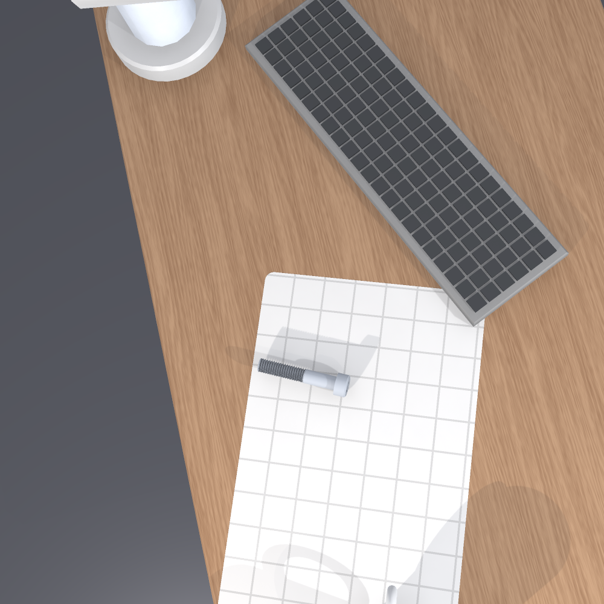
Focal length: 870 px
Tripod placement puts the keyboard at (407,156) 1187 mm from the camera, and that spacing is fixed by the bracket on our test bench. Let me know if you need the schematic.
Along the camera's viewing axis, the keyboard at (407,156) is 1187 mm out.
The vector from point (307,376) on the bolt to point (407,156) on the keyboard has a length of 330 mm.
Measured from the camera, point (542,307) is 1137 mm away.
